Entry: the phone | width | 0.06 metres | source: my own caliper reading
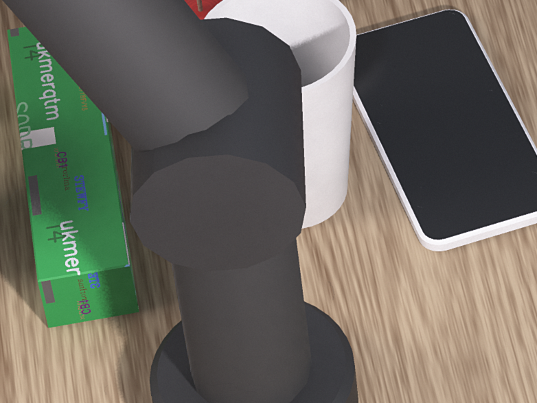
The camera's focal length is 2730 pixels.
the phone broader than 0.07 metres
No.
